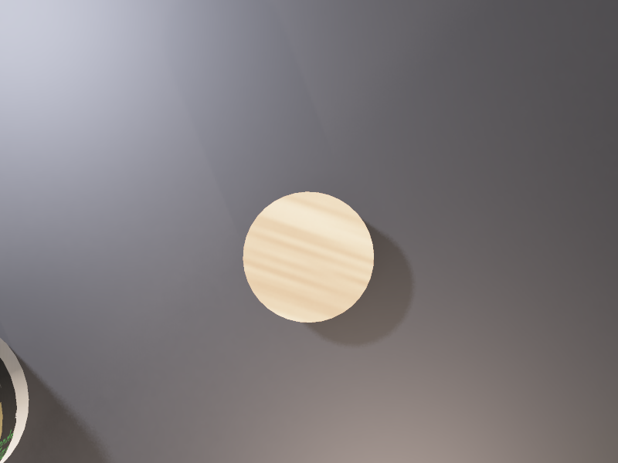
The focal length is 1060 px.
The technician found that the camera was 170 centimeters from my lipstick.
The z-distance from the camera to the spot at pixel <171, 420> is 36 centimeters.
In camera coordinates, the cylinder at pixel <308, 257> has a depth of 32 centimeters.
